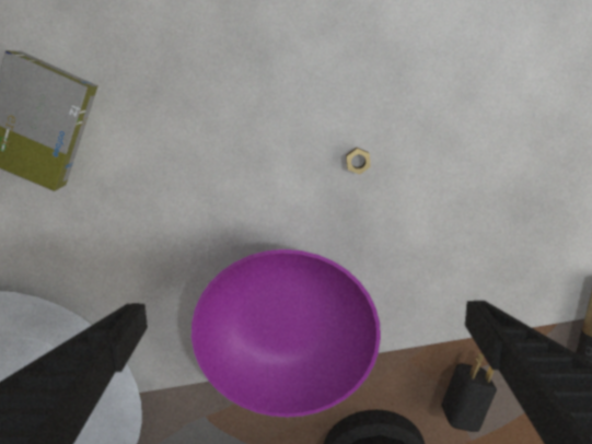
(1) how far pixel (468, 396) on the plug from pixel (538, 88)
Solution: 23 centimetres
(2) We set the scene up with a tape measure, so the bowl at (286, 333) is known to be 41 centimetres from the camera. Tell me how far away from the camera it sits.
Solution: 41 centimetres
